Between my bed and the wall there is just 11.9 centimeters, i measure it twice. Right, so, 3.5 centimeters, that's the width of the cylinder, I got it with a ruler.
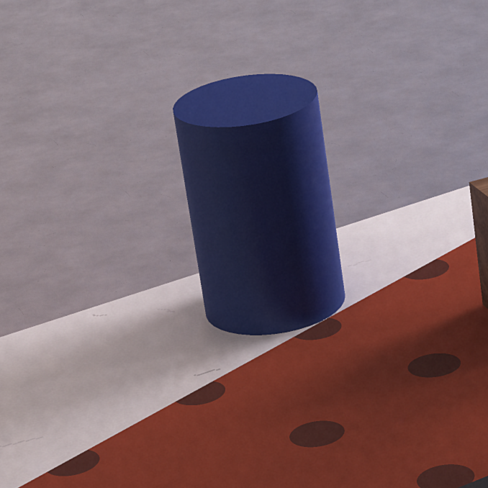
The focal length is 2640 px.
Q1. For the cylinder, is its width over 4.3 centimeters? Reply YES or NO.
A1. NO.

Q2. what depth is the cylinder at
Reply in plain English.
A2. 63.7 centimeters from the camera.

